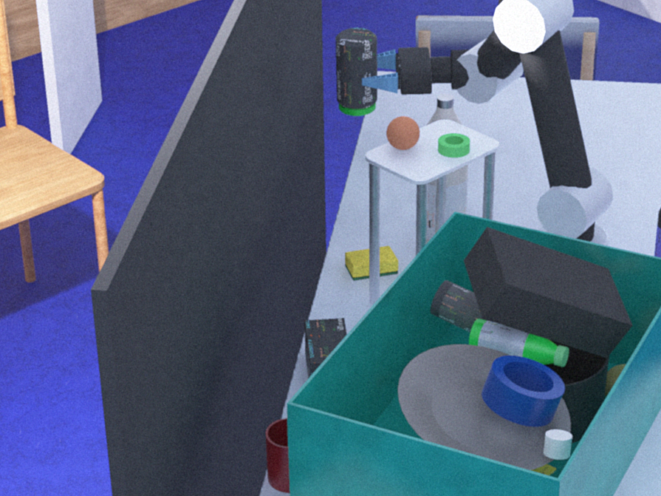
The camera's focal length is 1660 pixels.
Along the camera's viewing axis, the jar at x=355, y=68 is 10.3 ft out.
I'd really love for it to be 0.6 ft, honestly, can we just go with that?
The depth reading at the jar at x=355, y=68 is 10.3 ft.
